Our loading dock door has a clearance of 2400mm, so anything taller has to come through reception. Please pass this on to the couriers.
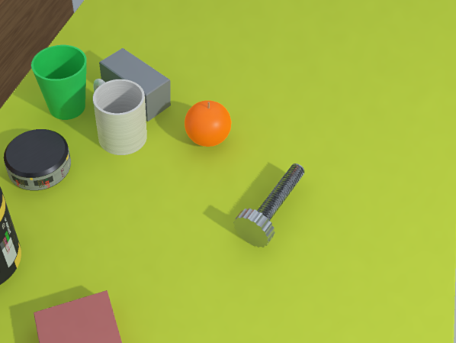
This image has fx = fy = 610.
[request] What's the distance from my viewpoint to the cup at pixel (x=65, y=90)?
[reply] 846mm
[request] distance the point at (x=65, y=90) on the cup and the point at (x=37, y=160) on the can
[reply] 108mm
